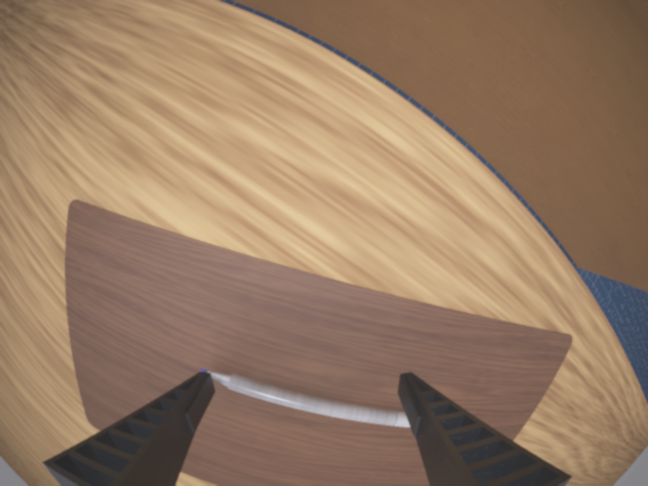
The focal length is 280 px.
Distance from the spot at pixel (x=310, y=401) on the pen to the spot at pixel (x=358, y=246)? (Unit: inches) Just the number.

3.4

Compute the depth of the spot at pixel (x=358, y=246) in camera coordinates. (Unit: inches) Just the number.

5.2

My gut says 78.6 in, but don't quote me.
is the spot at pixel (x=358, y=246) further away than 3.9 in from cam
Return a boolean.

True

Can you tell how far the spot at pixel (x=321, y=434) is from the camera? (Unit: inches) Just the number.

5.8

